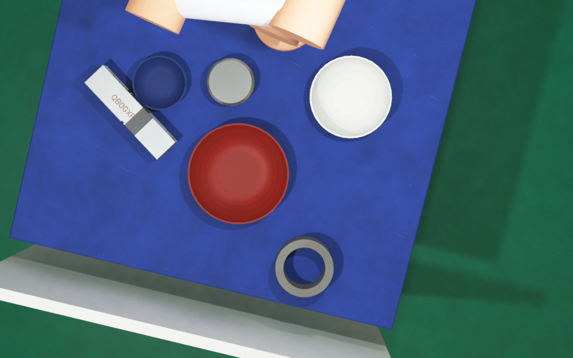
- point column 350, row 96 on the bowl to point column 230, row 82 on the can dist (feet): 0.7
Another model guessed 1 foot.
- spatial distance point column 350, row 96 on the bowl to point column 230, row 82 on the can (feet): 0.7
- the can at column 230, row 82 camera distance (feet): 5.2
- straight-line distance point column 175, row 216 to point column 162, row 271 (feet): 0.4
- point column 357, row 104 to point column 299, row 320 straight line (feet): 1.5
